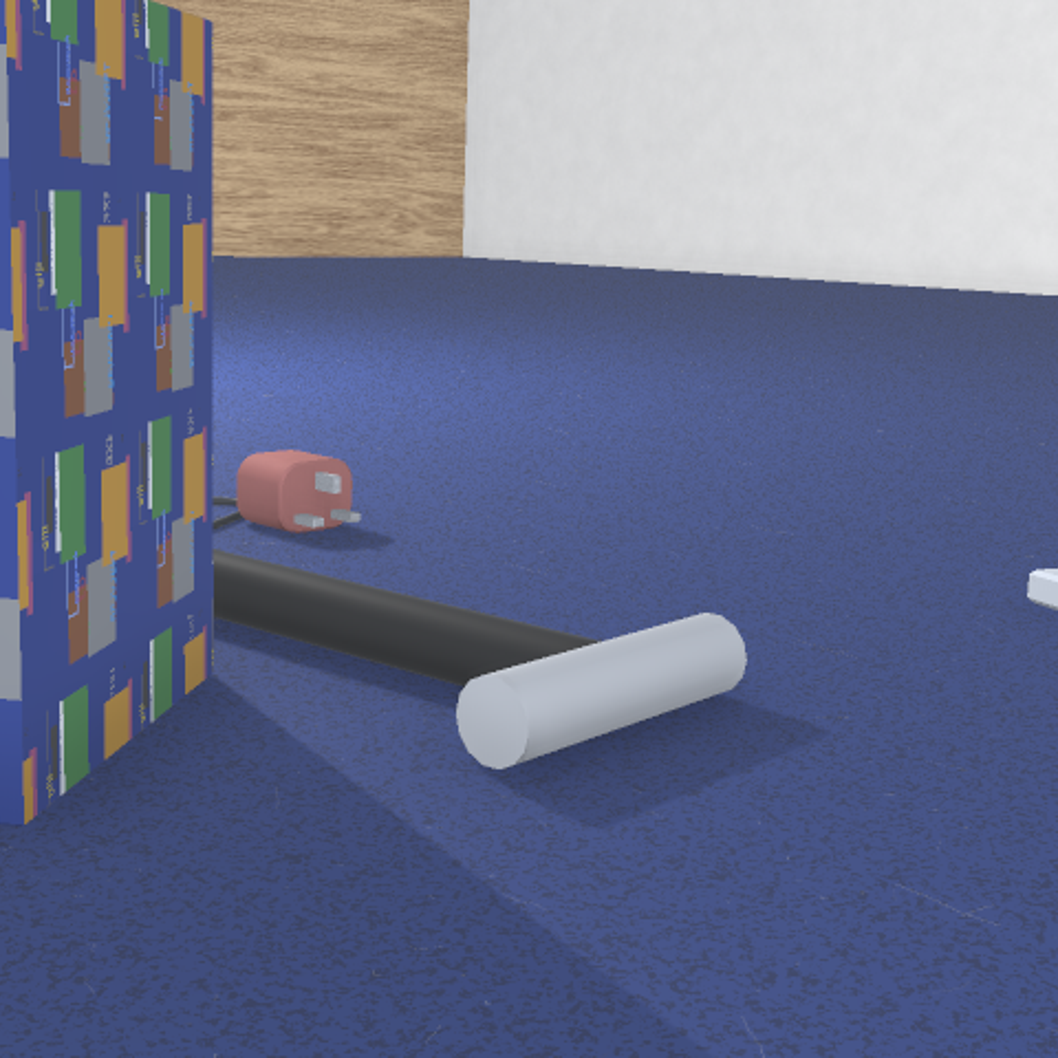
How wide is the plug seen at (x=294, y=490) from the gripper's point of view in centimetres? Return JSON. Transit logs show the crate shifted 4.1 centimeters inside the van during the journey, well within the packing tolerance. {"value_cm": 3.7}
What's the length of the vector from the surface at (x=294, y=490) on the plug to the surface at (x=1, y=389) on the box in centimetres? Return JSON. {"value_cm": 39.7}
